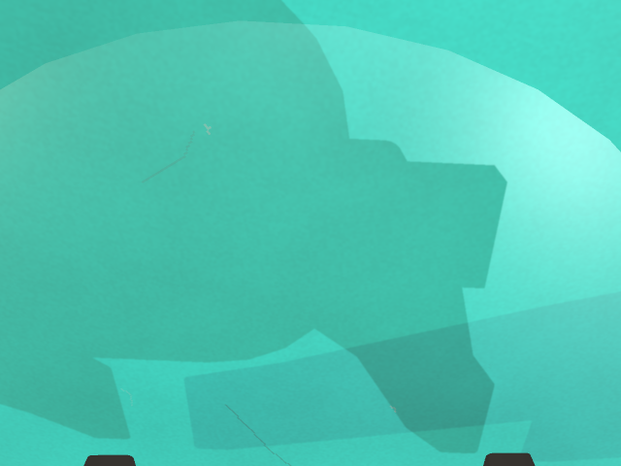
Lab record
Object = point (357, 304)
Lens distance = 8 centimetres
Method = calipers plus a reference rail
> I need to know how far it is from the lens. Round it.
8 centimetres
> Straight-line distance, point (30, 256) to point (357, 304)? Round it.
4 centimetres
